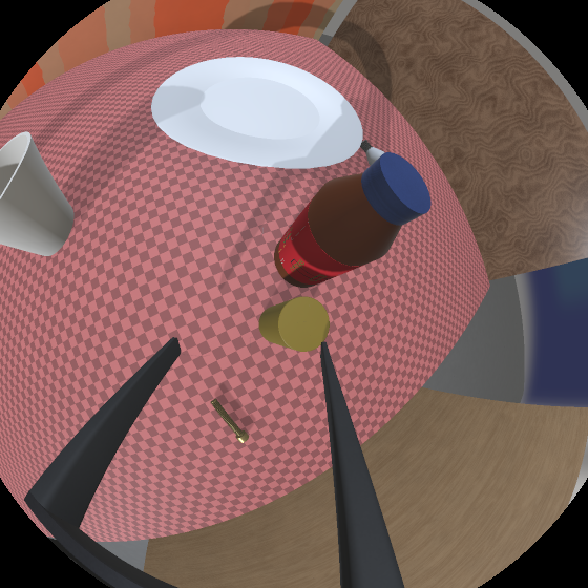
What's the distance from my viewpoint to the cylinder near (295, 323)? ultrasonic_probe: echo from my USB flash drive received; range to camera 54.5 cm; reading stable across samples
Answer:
Approximately 11.1 cm.
